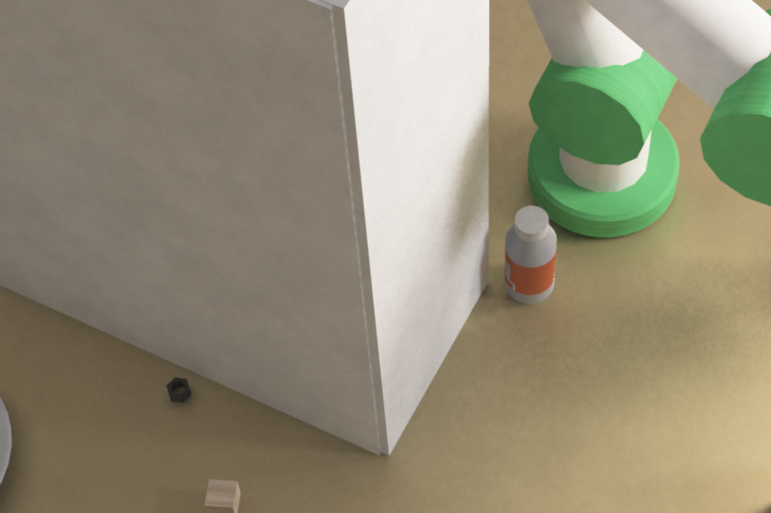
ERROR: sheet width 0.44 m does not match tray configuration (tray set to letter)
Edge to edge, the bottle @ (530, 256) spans 0.04 m.
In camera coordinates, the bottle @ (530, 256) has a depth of 1.58 m.
